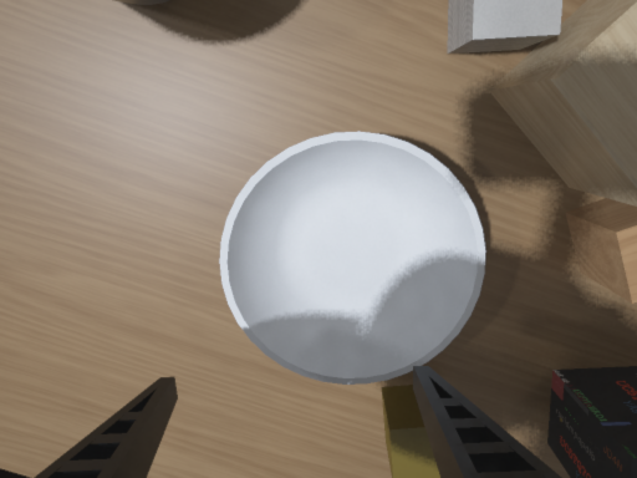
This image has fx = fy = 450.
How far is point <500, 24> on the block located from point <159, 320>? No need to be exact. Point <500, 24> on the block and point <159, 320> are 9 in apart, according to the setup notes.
9 in
